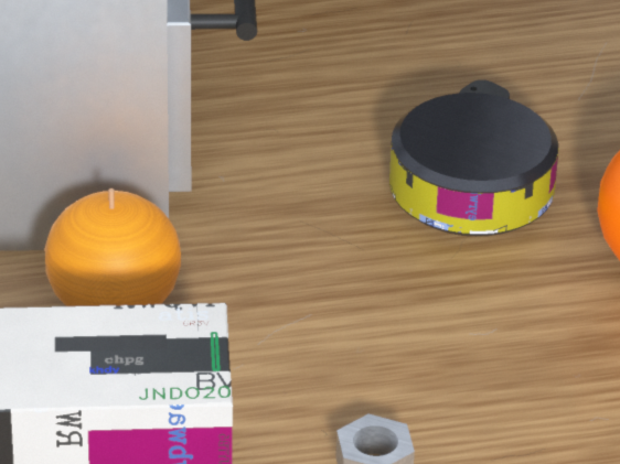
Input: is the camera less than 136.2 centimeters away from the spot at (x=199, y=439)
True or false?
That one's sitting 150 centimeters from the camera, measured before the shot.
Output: false
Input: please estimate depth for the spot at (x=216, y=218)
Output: The depth is 177.9 centimeters.
